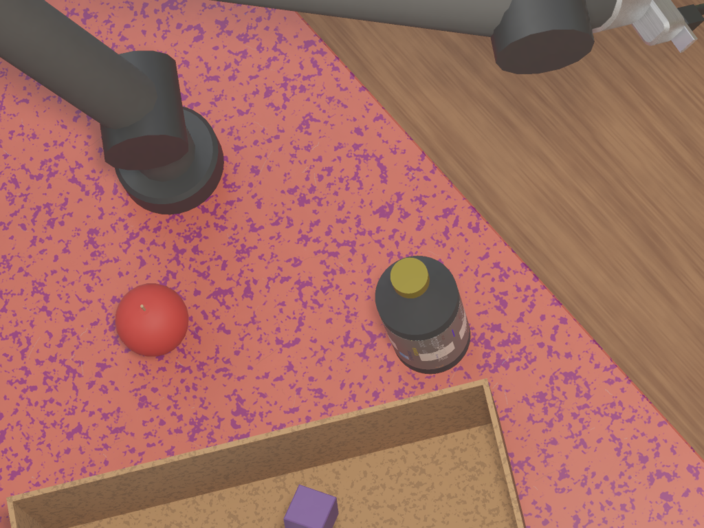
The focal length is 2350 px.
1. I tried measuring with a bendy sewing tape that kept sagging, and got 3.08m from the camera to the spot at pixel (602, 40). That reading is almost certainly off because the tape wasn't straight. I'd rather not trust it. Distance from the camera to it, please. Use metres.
2.82
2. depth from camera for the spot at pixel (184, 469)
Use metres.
1.92
